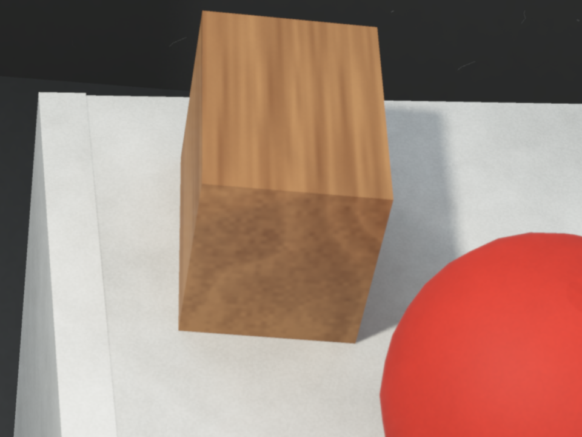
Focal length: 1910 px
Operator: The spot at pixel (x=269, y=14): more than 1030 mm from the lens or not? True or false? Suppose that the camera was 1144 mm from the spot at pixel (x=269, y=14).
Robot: True.
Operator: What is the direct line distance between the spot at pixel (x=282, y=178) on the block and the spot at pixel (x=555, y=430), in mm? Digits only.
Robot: 130
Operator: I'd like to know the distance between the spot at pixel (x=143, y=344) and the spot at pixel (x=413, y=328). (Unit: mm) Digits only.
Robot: 116
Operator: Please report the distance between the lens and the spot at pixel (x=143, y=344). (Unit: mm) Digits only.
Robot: 661
